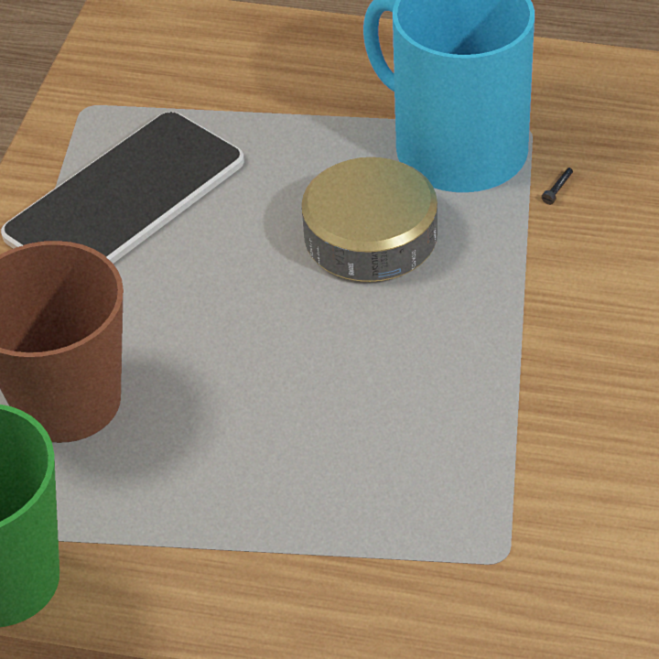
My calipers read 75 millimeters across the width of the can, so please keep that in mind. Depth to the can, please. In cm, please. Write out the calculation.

Actual size ≈ 7.5 cm (given)
Edge pixels: (303, 224), (437, 213)
Apparent size = √((437 - 303)² + (224 - 213)²) = 134 px
Focal length ≈ 1780 px
Distance = focal length · actual size / apparent size = 1780 · 7.5 / 134 = 99.6 cm
